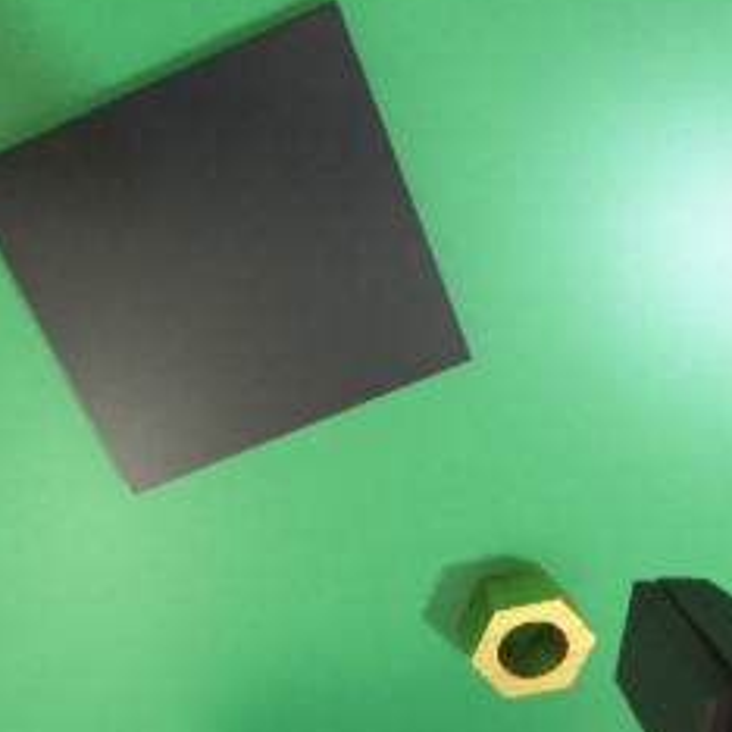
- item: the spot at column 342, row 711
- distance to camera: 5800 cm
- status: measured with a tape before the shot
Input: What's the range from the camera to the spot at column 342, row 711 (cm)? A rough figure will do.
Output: It looks closer to 20 cm, so I'd double-check that 5800 cm.
